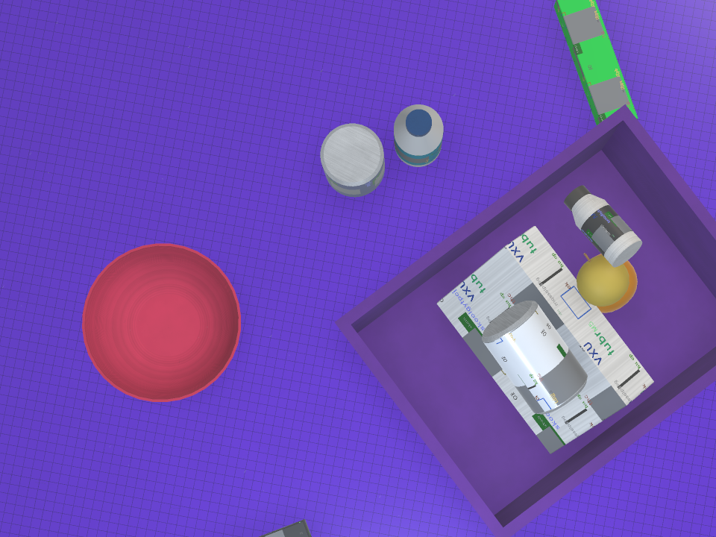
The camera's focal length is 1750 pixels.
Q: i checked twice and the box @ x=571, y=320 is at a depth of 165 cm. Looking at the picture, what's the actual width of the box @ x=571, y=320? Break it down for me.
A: Depth ≈ 165.0 cm (your figure)
Edge pixels: (484, 263), (604, 420)
Size in the image = √((604 - 484)² + (420 - 263)²) = 198 px
Physical size = depth × size in the image / focal length = 165.0 × 198 / 1750 = 18.7 cm
